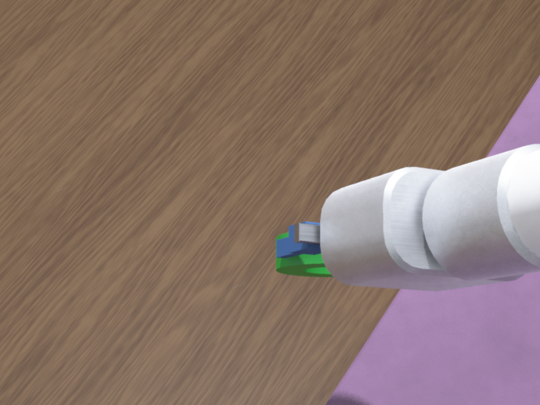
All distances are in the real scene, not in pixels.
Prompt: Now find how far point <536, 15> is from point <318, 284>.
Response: about 29.9 inches

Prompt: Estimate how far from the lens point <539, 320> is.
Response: about 27.6 inches

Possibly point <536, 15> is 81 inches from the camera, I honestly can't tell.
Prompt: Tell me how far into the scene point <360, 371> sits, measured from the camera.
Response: about 26.7 inches

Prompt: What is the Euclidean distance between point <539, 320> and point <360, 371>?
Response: about 5.1 inches

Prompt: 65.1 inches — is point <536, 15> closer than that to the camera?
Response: no

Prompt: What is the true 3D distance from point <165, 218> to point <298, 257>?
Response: about 47.3 inches

